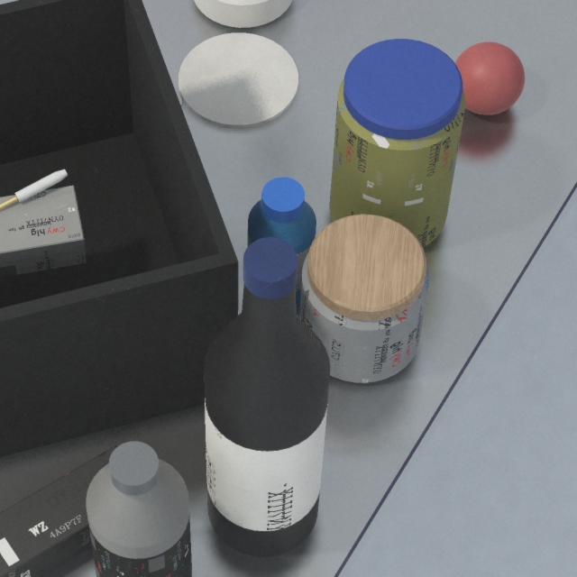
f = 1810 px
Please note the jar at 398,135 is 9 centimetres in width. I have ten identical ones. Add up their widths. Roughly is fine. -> 90 centimetres
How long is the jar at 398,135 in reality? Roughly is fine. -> around 13 centimetres
